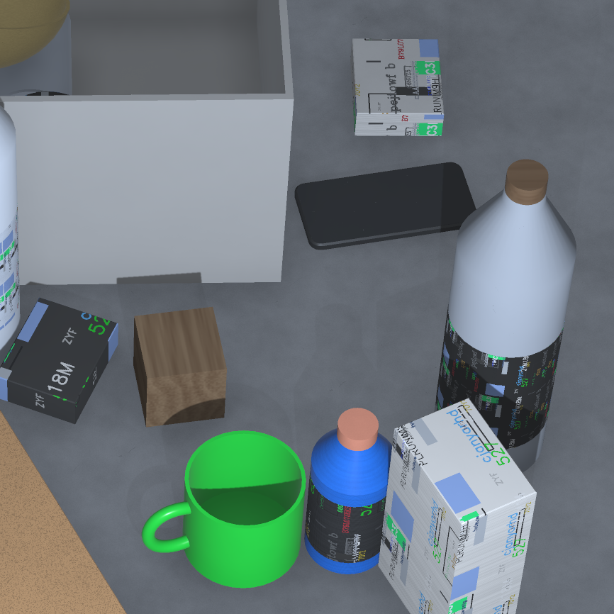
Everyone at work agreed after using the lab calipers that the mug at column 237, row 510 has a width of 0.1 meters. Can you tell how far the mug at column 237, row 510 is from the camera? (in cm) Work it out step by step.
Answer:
Physical size = 10.0 cm (given)
Opposite edges: (184, 479), (301, 538)
Size in pixels = √((301 − 184)² + (538 − 479)²) = 131 px
Focal length ≈ 3410 px
Depth = focal length × physical size ÷ size in pixels = 3410 × 10.0 ÷ 131 = 260.3 cm
